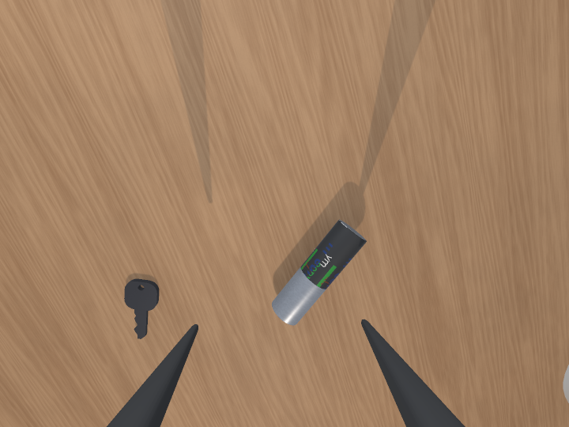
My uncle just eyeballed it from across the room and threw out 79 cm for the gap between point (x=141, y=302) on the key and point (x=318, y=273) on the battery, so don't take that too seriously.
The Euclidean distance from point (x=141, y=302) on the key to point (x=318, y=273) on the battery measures 11.9 cm.
